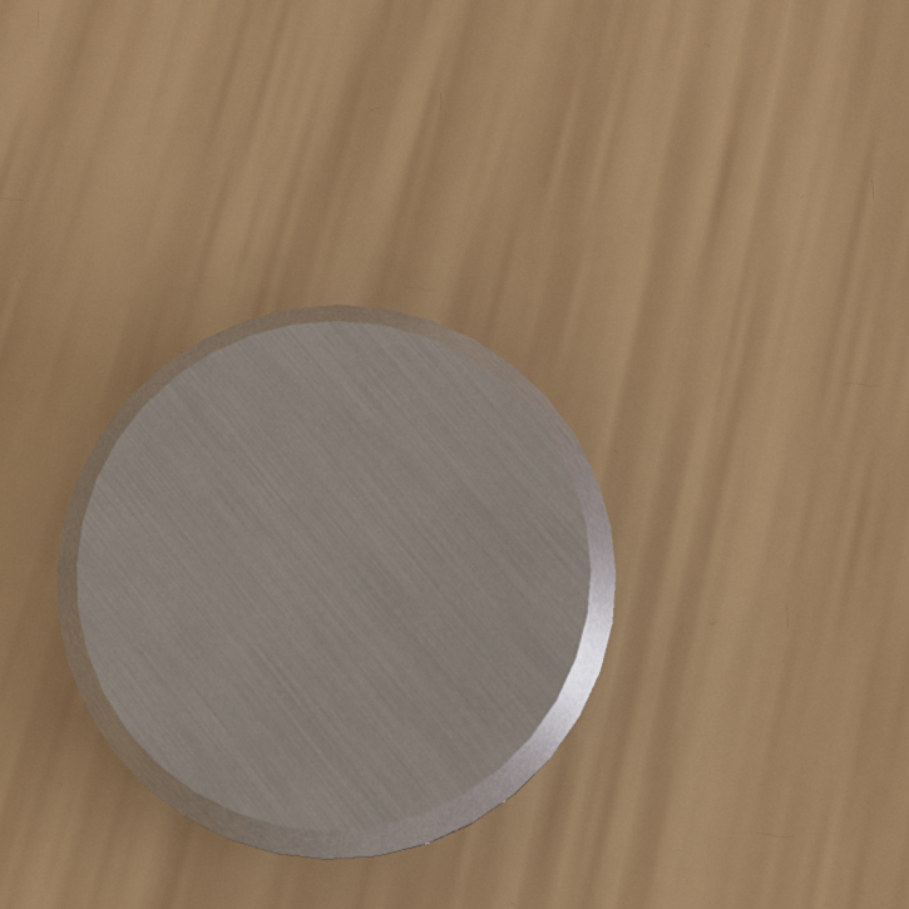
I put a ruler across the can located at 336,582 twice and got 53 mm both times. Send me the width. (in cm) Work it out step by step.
Physical size ≈ 5.3 cm (as stated)
Answer: 5.3 cm
